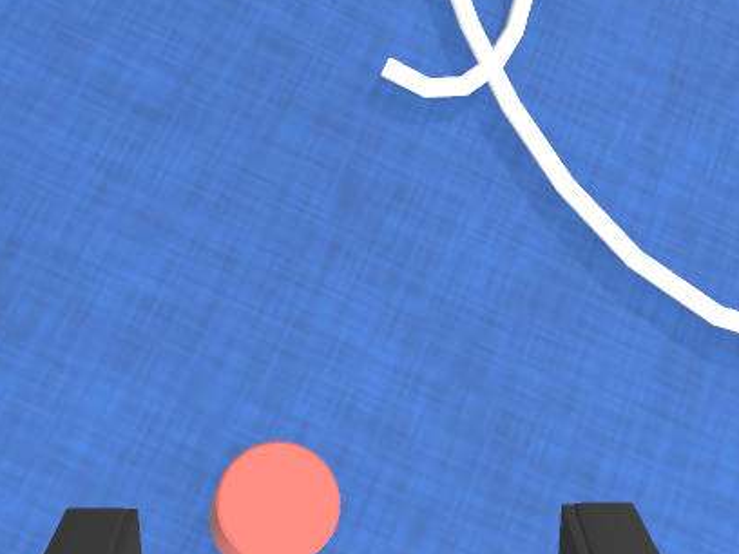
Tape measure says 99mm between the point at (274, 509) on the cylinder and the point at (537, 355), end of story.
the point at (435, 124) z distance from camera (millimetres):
375
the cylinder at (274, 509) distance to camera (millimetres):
298
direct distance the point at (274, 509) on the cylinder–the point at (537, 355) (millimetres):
99
